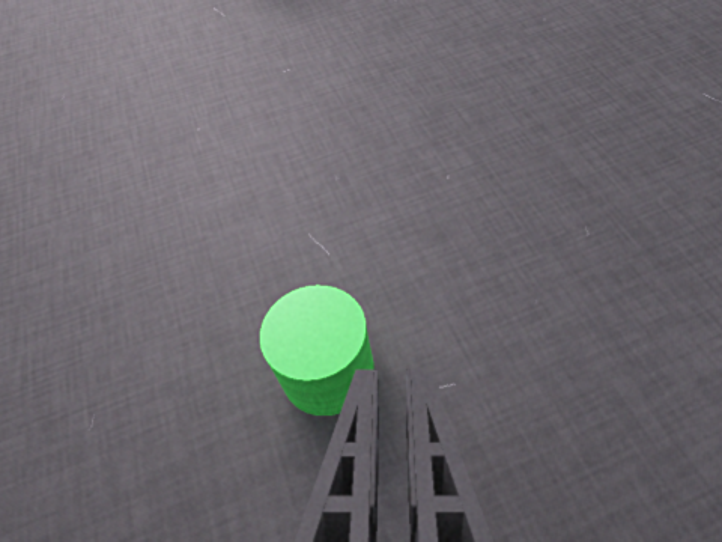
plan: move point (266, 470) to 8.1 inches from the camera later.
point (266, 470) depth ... 6.1 inches
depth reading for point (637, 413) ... 6 inches
